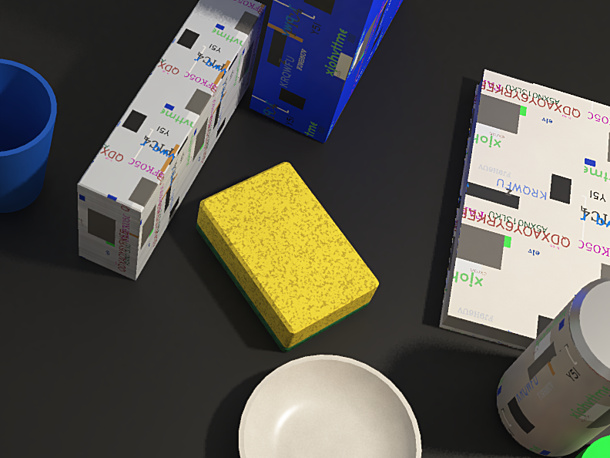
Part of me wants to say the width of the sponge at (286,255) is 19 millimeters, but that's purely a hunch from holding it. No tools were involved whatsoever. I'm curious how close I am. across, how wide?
Around 72 millimeters.
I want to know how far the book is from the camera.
Around 693 millimeters.
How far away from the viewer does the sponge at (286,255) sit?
Around 612 millimeters.
